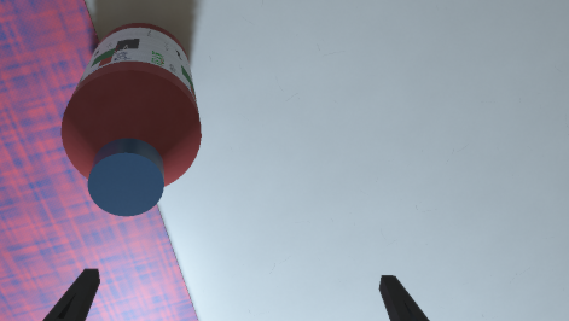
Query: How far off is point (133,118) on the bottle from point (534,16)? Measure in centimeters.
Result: 32.3 cm
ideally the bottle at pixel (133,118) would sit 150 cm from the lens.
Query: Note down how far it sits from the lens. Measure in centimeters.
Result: 18.5 cm
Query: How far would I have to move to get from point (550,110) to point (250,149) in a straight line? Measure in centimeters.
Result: 26.1 cm
